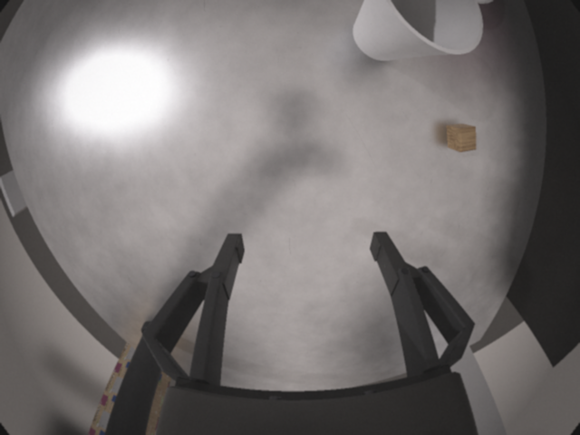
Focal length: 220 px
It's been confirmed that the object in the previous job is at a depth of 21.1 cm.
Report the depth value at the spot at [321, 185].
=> Roughly 24.3 cm.
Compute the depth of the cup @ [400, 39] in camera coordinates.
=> Roughly 10 cm.
